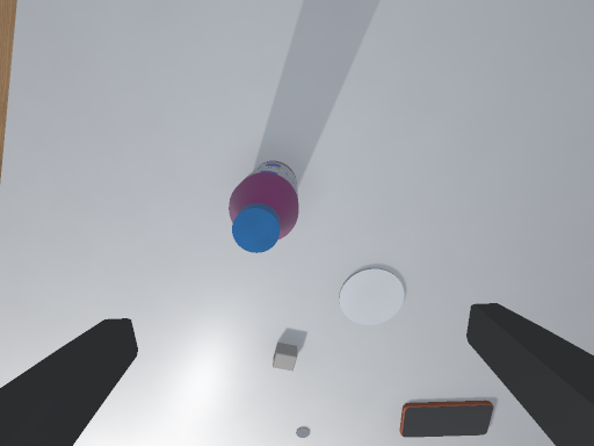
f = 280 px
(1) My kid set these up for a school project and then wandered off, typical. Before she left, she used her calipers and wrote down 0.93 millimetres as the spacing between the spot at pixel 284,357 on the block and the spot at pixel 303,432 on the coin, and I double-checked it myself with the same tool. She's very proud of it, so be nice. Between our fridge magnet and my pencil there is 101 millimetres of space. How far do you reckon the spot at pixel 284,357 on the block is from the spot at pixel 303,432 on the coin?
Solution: It looks closer to 177 millimetres, so I'd double-check that 0.93 millimetres.
